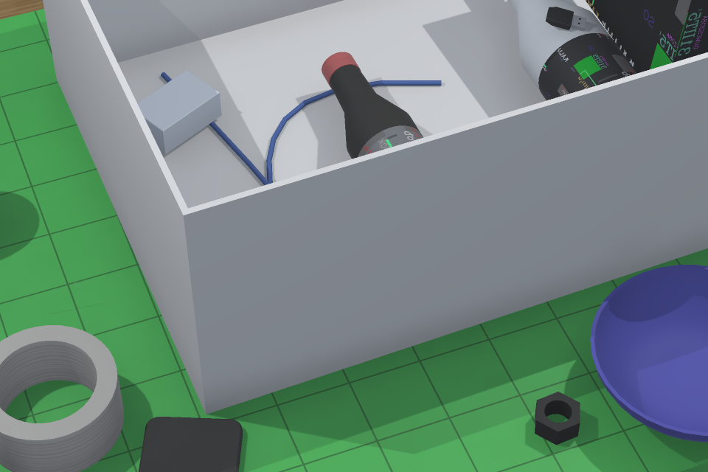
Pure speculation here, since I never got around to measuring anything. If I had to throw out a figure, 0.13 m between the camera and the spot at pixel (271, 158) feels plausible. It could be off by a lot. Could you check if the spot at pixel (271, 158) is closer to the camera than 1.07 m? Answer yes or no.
No

